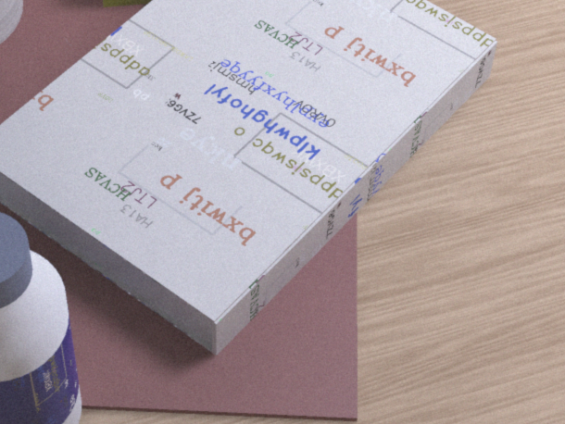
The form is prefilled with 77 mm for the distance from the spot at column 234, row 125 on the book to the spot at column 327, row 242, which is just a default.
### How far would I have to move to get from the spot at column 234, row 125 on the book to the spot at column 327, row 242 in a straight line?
The distance is about 60 mm.

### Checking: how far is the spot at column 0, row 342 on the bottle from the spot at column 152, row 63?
It comes to 183 mm.

